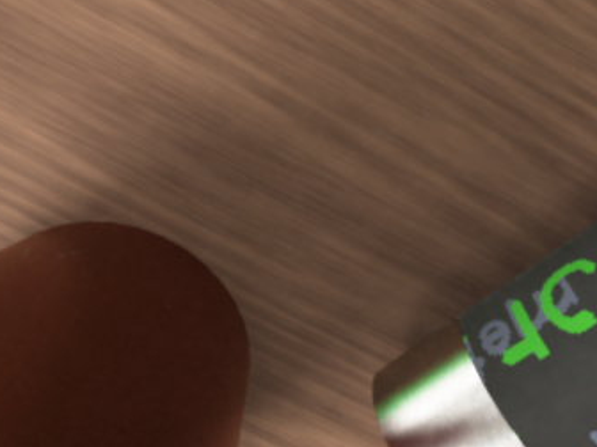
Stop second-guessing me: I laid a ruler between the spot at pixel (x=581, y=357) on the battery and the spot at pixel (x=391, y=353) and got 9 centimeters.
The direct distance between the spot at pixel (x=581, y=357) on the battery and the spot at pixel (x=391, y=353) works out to 9 centimeters.
